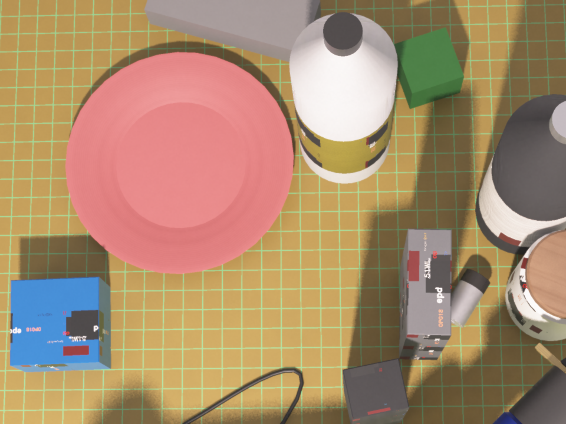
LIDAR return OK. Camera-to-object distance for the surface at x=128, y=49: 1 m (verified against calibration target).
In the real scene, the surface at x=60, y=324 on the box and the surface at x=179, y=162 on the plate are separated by 0.149 m, point to point.
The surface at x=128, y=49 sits 1 m from the camera.
